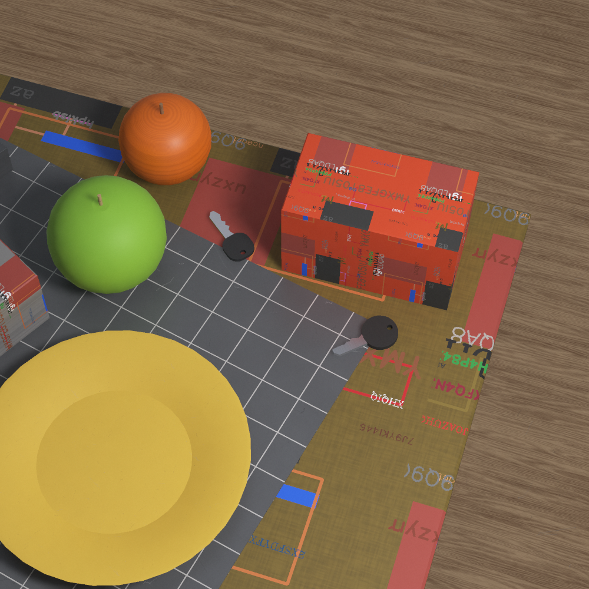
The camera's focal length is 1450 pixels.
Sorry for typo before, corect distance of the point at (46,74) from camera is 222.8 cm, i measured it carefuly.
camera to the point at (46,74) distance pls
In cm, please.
222.8 centimetres

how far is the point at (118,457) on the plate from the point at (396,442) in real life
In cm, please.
18.3 centimetres

